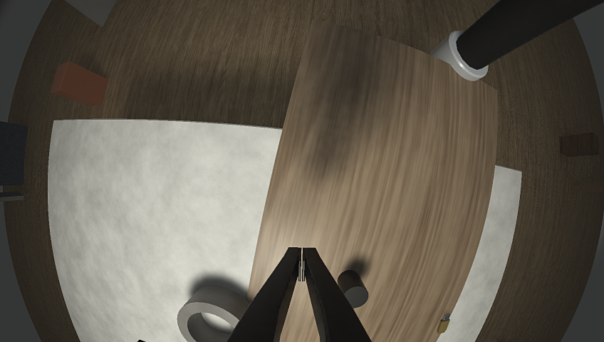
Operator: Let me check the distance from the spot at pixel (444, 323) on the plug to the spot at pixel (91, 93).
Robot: 70.2 inches
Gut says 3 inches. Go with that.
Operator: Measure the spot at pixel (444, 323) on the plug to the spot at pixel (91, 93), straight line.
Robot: 70.2 inches
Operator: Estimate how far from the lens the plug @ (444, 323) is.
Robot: 10.1 inches
